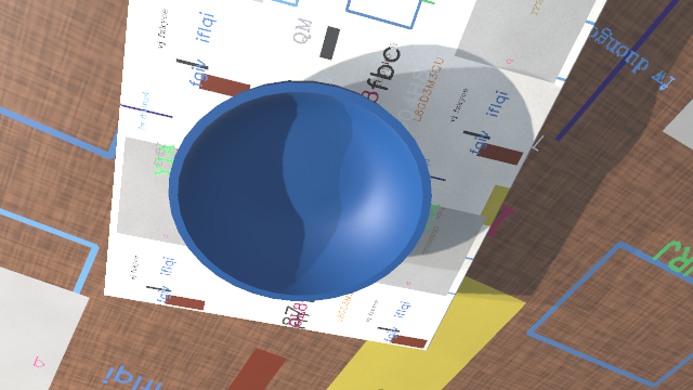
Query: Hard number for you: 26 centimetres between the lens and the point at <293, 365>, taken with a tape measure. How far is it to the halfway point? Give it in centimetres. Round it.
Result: That would be 13 centimetres.
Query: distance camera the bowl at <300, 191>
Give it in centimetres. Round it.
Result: It's 17 centimetres away.
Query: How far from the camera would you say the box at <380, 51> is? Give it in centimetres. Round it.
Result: 15 centimetres from the camera.
